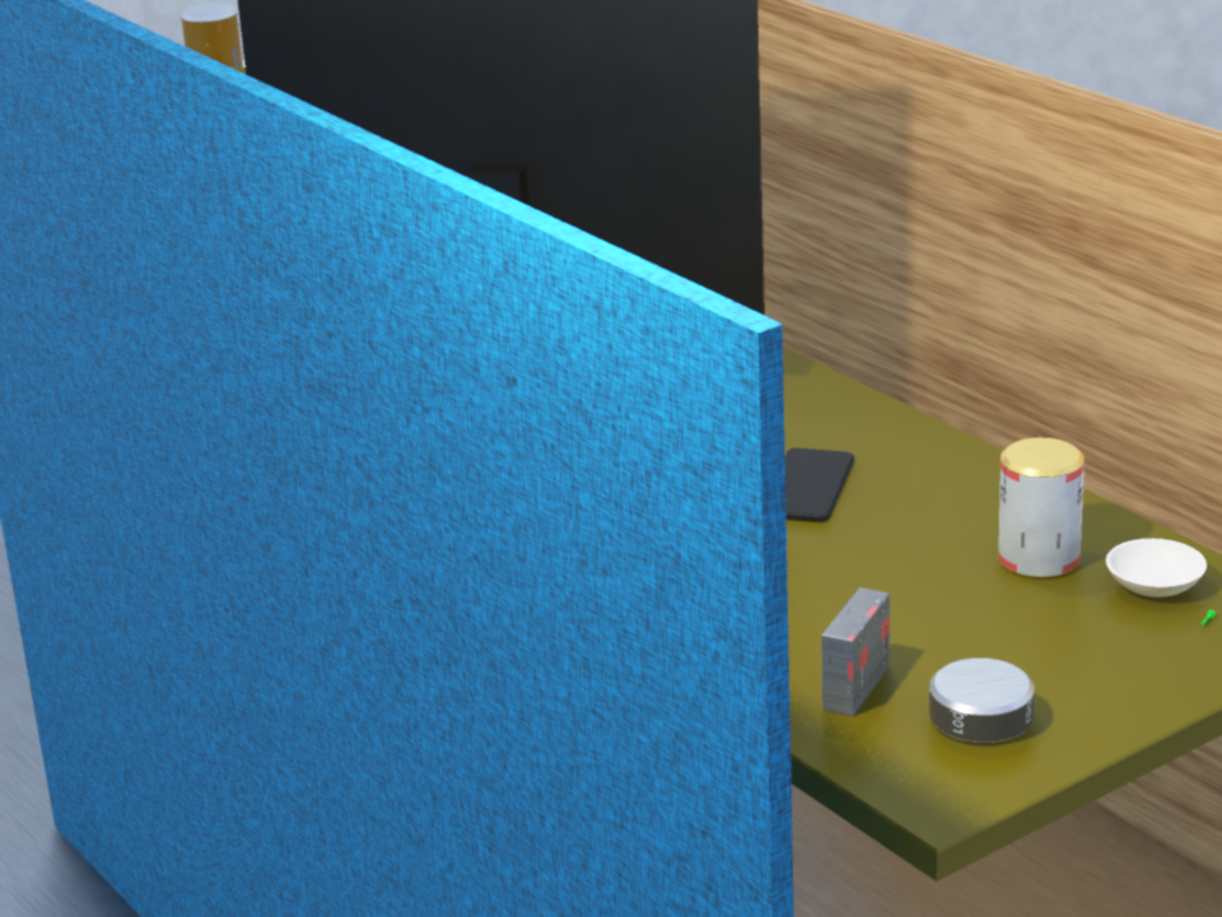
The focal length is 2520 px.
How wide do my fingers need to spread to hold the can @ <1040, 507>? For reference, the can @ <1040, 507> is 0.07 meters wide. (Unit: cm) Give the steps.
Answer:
Real size = 7.0 cm (as stated)
Answer: 7.0 cm
